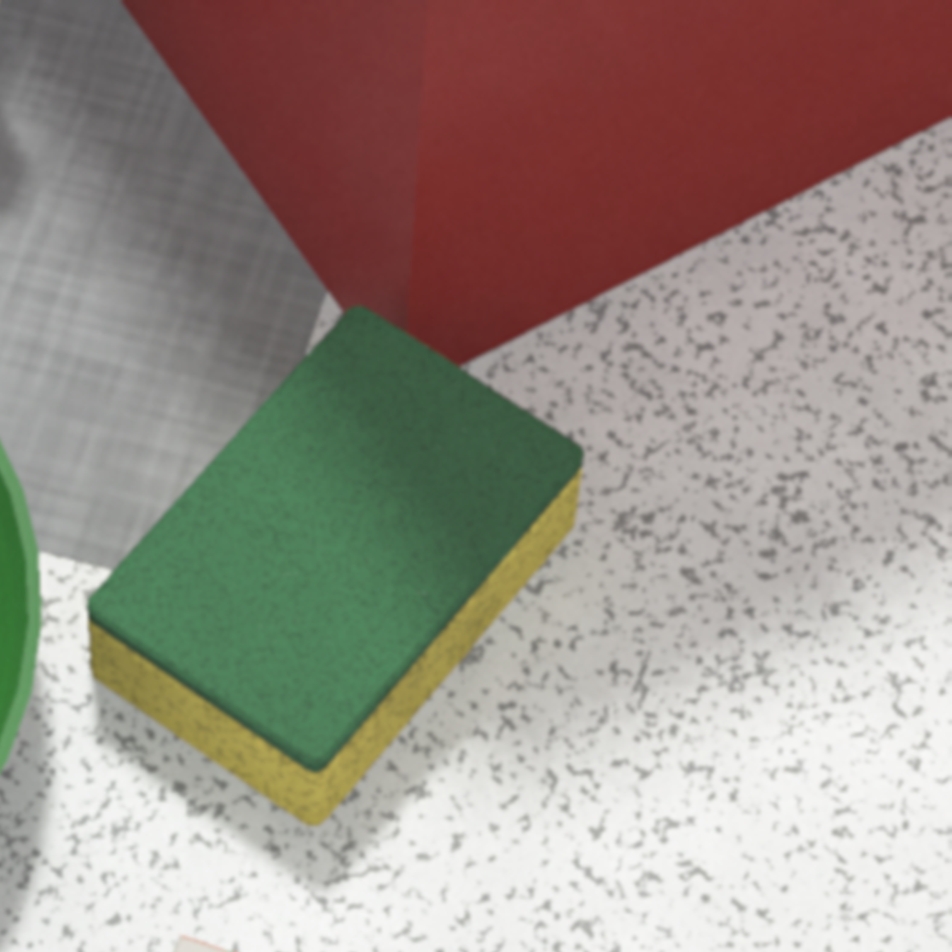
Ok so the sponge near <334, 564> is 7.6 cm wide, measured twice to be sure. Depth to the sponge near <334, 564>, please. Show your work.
Physical span = 7.6 cm (from the question)
Opposite edges: (215, 459), (457, 663)
Apparent span = √((457 − 215)² + (663 − 459)²) = 317 px
Focal length ≈ 4470 px
Distance = focal length × physical span ÷ apparent span = 4470 × 7.6 ÷ 317 = 107.2 cm
